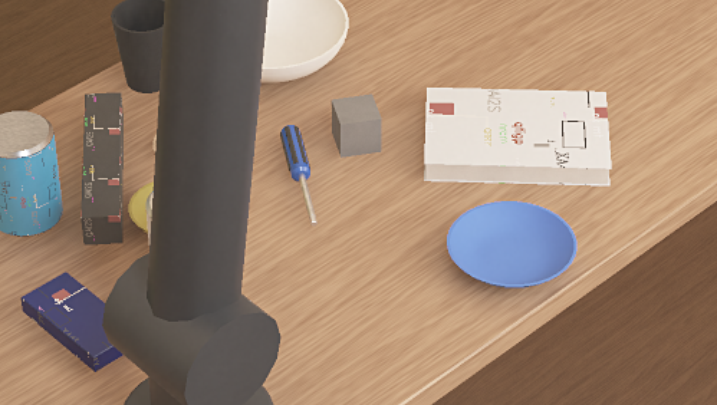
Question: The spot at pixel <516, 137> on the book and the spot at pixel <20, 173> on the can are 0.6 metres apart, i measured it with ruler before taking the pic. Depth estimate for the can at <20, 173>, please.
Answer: It's 2.4 metres away.

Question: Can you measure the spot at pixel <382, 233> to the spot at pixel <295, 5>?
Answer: 0.4 metres

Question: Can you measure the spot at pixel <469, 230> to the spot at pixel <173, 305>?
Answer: 0.5 metres

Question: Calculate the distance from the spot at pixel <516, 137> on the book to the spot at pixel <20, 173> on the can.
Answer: According to the information above, 0.6 metres.

